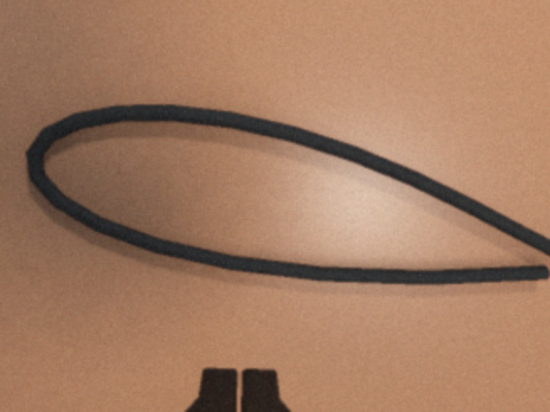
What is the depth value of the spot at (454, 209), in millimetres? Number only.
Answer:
174
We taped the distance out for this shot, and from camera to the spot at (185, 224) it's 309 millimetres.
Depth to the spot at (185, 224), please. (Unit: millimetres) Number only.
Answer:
309
